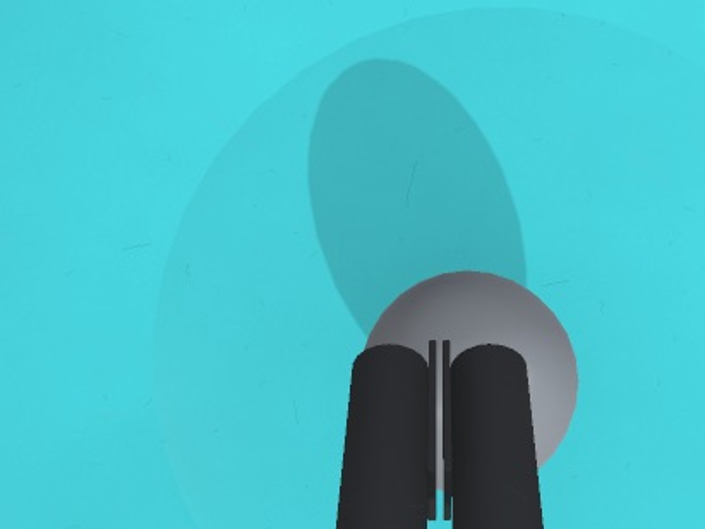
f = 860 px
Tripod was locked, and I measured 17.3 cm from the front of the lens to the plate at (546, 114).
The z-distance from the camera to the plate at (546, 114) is 17.3 cm.
